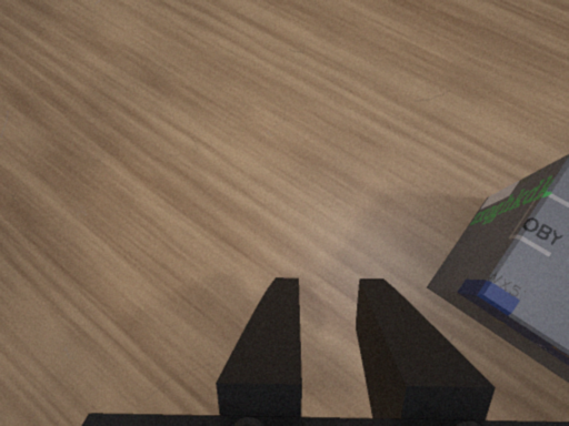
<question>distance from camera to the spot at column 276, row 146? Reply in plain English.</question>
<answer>The depth is 5.7 inches.</answer>
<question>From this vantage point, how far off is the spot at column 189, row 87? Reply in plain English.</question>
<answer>Roughly 6.1 inches from the viewpoint.</answer>
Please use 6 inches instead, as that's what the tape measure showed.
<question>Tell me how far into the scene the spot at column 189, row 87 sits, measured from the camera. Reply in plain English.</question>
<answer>That's 6 inches.</answer>
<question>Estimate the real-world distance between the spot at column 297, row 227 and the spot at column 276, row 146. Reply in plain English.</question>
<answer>It comes to 1.3 inches.</answer>
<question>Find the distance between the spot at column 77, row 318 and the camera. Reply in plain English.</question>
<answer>5.6 inches.</answer>
